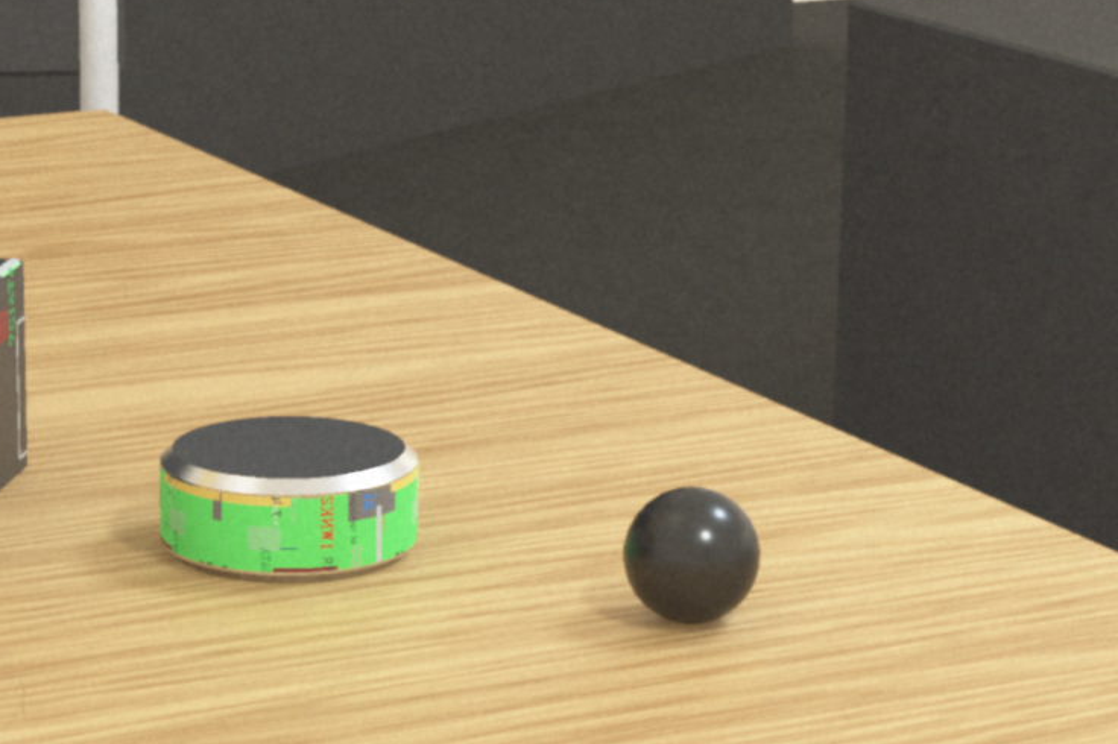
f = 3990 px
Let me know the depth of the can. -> 4.2ft
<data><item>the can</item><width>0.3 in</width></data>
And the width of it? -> Roughly 0.3ft. The 0.3 in figure must have the wrong number or unit.
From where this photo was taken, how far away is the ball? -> 4ft
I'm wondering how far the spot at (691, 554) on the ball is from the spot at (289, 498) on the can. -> 0.4ft
